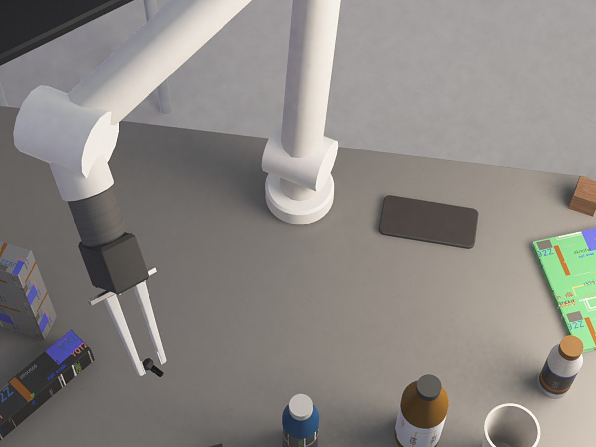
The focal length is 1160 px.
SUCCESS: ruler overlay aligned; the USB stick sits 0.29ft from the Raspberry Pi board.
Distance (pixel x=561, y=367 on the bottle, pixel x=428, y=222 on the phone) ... 1.1ft.
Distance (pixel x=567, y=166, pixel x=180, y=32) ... 5.5ft.
